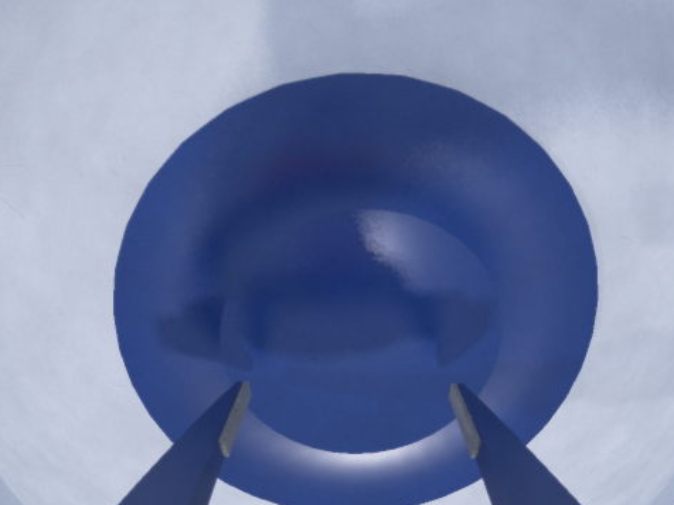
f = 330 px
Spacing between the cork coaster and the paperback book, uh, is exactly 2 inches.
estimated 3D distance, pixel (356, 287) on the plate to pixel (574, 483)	10.7 inches
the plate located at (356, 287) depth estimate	5.1 inches
